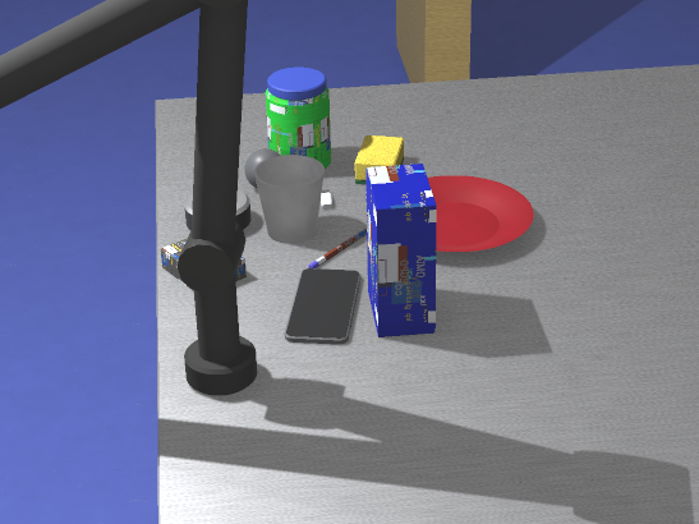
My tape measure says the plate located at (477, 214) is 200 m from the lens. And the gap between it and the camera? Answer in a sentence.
It looks closer to 198 centimetres, so I'd double-check that 200 m.

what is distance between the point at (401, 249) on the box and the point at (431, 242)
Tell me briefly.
3 centimetres

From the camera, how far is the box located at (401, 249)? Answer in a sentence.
The box located at (401, 249) sits about 168 centimetres away.

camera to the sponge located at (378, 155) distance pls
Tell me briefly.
Depth: 206 centimetres.

